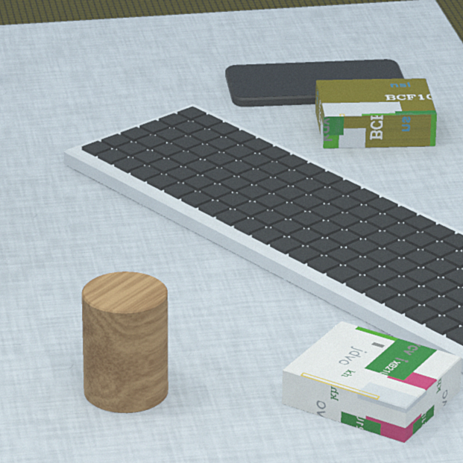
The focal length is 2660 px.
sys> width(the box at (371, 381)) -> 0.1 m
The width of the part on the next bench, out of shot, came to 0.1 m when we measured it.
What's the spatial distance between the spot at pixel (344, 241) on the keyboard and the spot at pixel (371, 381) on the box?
0.2 m
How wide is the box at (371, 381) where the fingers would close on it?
0.1 m
